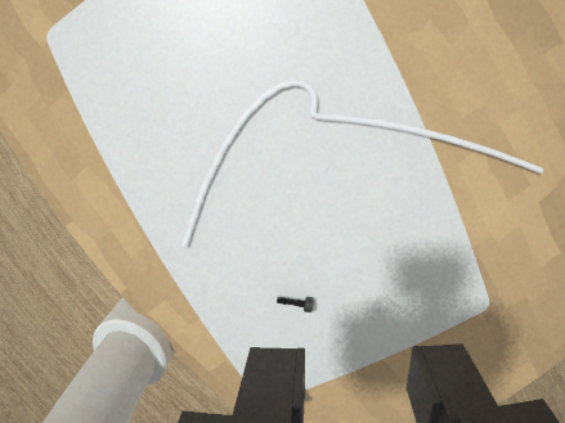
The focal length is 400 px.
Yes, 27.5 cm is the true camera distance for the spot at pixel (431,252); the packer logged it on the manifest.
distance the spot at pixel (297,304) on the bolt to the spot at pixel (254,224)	6.6 cm.
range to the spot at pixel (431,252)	27.5 cm.
